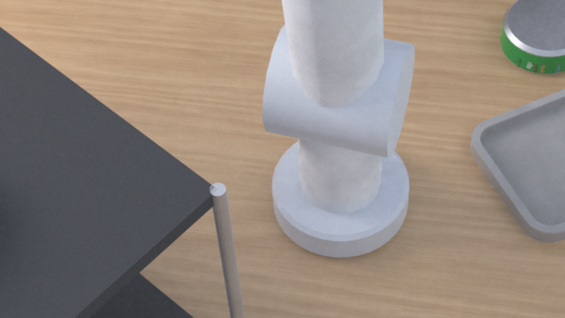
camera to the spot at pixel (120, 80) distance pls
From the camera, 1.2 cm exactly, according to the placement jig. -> It looks closer to 1.178 m, so I'd double-check that 1.2 cm.
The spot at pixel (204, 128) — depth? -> 1.137 m
